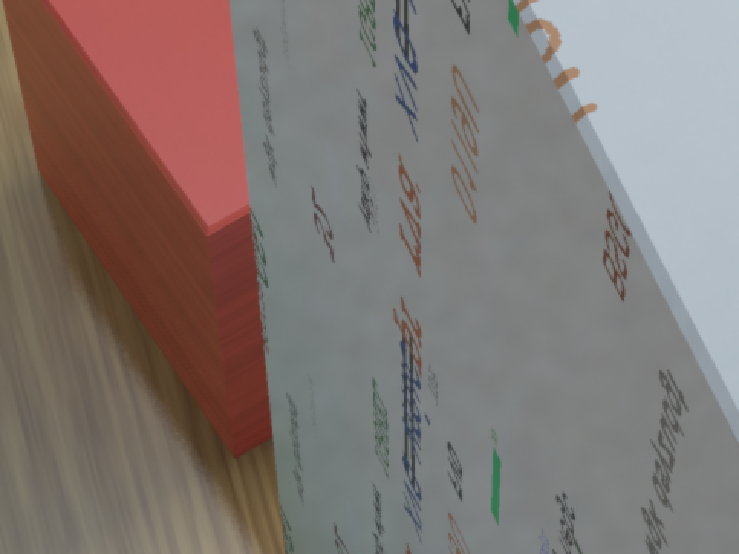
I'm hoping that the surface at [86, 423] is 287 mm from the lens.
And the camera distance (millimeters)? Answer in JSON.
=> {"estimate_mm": 550}
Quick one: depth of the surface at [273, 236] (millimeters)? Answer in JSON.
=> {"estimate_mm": 408}
